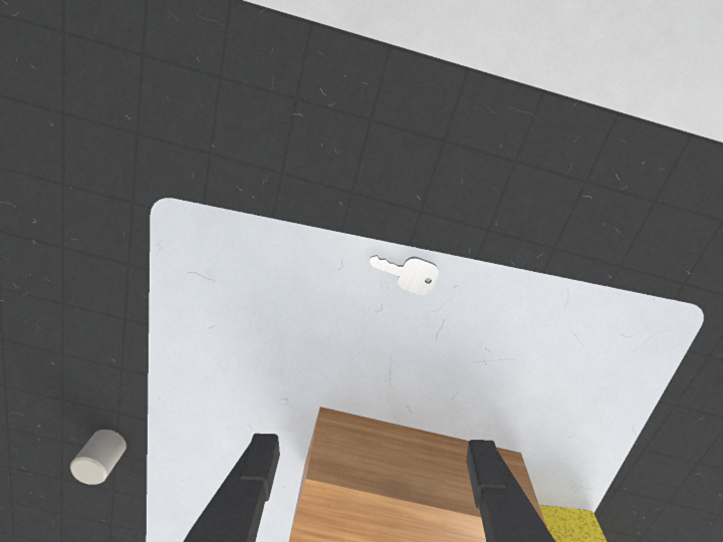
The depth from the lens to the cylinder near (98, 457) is 32.2 cm.
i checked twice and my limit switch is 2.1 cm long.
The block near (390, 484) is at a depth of 28 cm.
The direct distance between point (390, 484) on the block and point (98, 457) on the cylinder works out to 20.1 cm.
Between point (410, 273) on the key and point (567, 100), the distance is 12.2 cm.
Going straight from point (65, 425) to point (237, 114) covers 26.4 cm.
